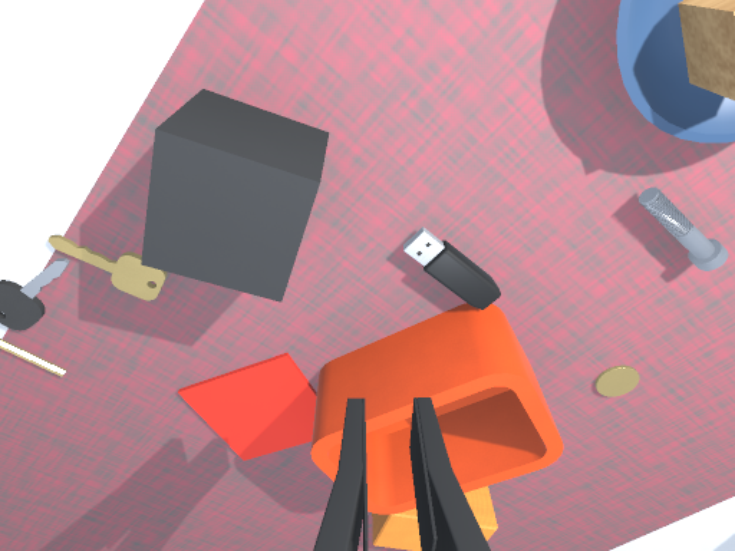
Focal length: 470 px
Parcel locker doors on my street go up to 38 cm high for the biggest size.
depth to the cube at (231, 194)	13.6 cm
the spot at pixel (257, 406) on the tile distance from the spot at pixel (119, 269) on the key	10.1 cm
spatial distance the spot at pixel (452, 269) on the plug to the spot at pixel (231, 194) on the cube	9.7 cm
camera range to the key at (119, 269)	20.2 cm
